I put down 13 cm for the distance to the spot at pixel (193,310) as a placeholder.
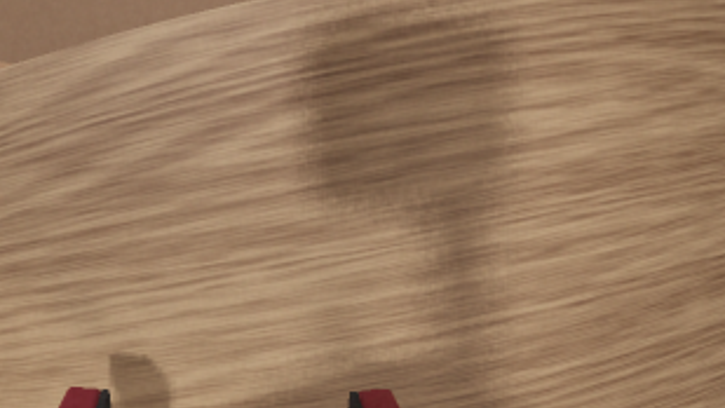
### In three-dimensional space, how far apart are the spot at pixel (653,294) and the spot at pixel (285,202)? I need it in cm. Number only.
11.5

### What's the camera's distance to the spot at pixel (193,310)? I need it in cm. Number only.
14.7

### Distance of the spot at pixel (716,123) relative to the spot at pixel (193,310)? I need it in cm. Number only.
15.7

